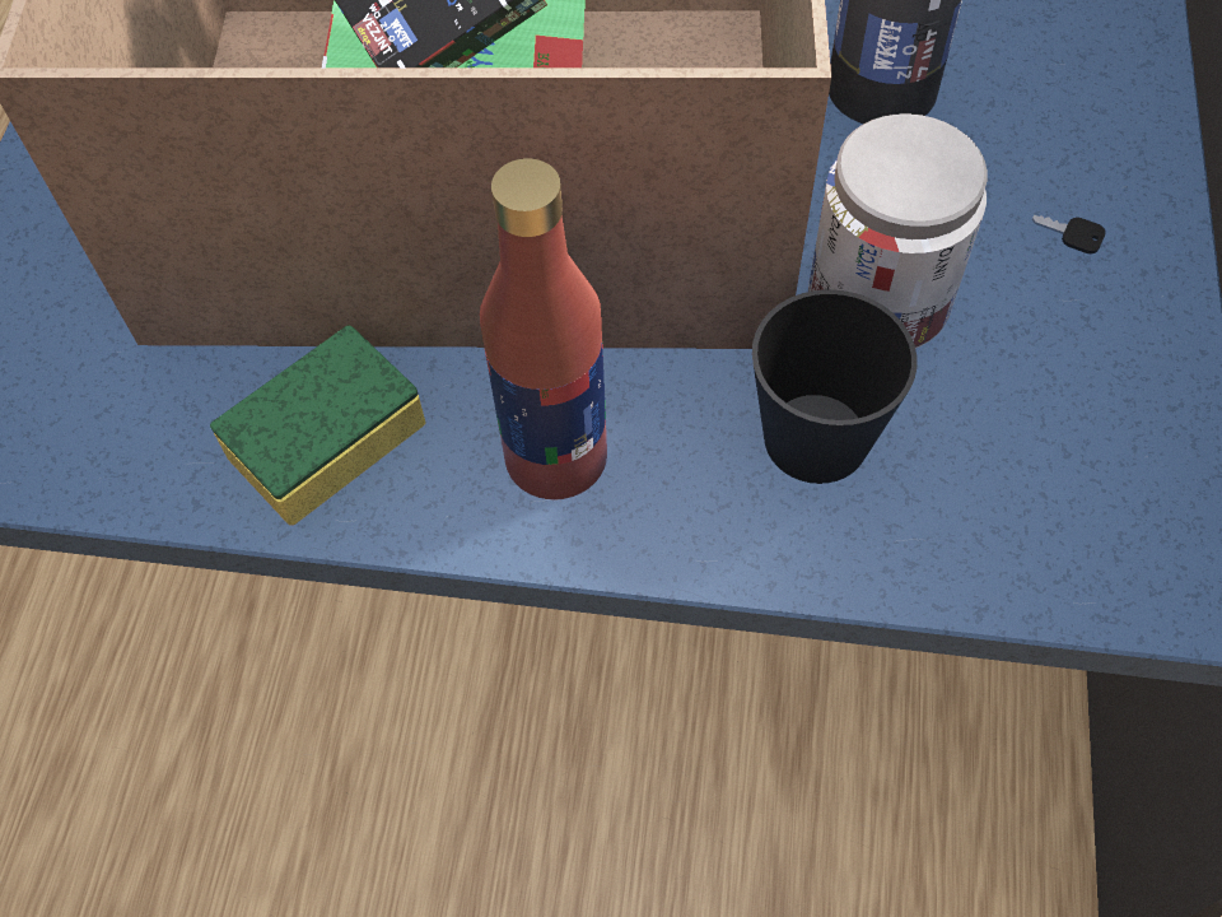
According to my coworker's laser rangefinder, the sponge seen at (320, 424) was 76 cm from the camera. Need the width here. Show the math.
Distance = 76.0 cm (from the question)
Endpoints: (282, 372), (360, 473)
Size in the image = √((360 - 282)² + (473 - 372)²) = 128 px
Focal length ≈ 1320 px
Real size = distance × size in the image / focal length = 76.0 × 128 / 1320 = 7.4 cm
